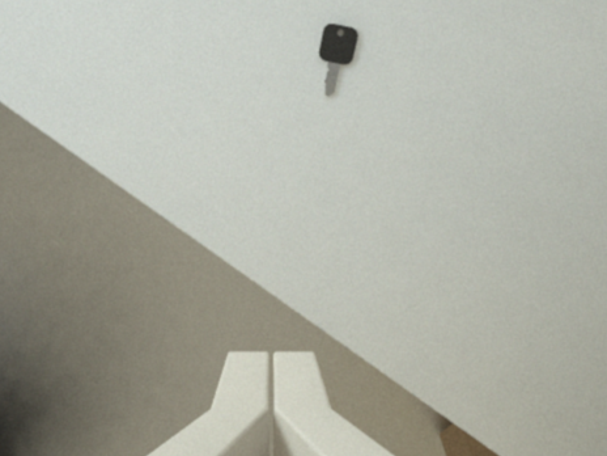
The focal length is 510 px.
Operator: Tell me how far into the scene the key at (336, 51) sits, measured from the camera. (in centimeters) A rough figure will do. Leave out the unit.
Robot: 33
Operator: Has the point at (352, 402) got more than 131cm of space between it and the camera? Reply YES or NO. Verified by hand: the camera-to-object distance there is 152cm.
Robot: YES.
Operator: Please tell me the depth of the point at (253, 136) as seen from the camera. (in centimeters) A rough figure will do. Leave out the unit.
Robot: 35
